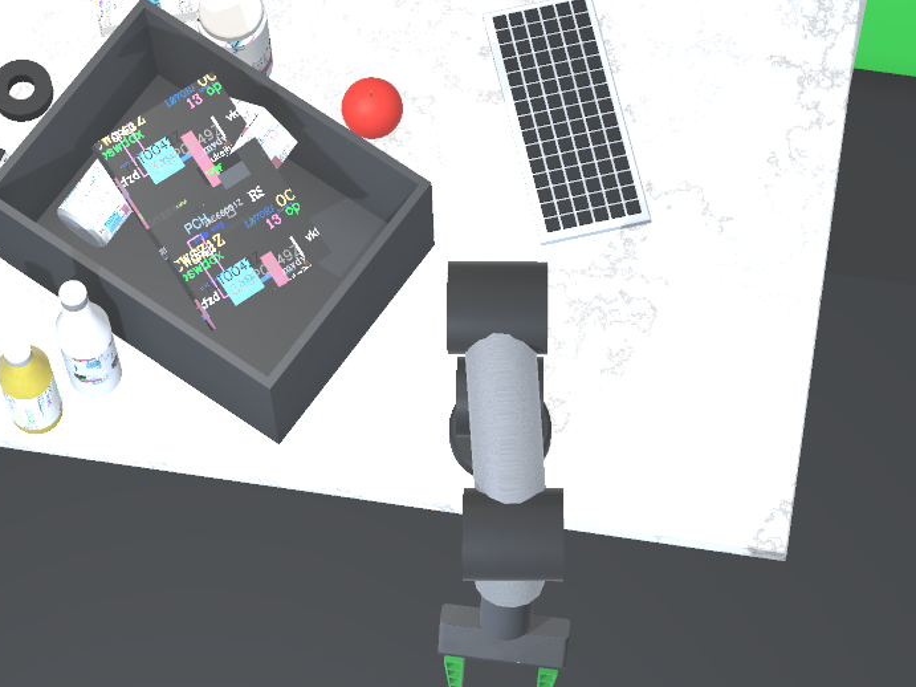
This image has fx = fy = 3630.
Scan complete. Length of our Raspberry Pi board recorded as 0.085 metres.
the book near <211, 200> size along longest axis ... 0.24 metres
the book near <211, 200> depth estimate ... 3.98 metres
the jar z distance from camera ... 4.1 metres
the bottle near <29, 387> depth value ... 3.96 metres
